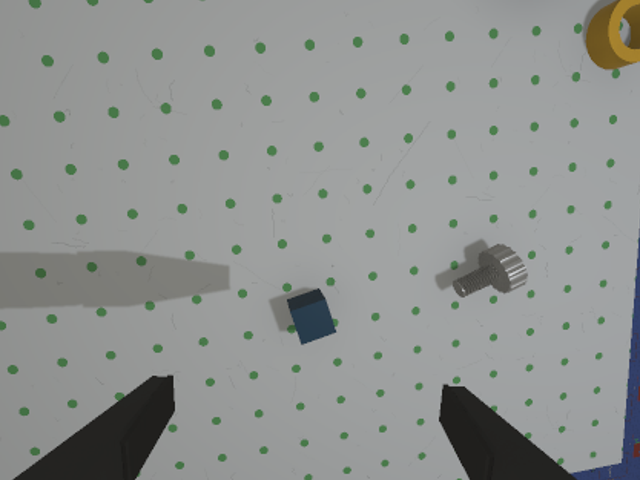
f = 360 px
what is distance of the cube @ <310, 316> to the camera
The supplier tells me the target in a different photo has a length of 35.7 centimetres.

Approximately 26.9 centimetres

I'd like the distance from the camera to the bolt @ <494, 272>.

Approximately 29.5 centimetres

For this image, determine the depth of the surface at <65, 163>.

Approximately 24.8 centimetres

